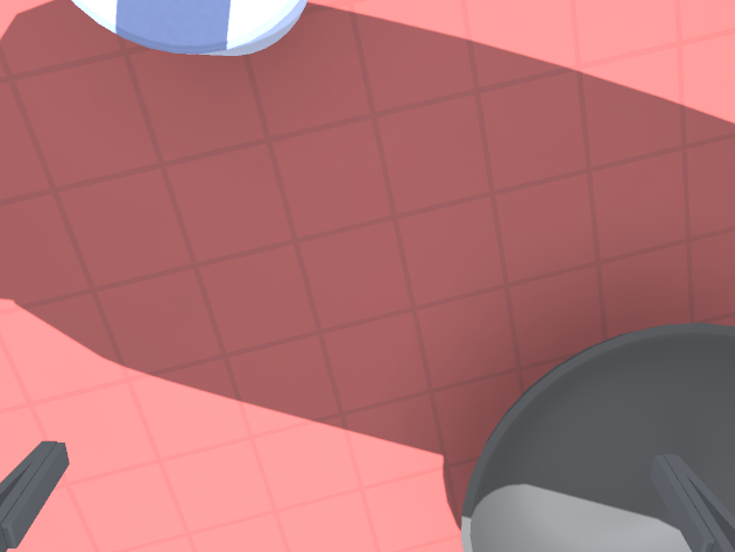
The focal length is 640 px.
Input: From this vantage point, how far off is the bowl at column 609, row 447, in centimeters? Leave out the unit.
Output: 23.3
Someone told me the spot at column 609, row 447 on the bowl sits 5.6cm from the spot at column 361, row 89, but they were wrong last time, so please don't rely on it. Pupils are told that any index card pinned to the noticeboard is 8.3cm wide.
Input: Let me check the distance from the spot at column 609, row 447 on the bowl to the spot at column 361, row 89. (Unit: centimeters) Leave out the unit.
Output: 15.4
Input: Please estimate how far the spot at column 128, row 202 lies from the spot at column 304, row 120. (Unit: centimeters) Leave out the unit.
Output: 5.7
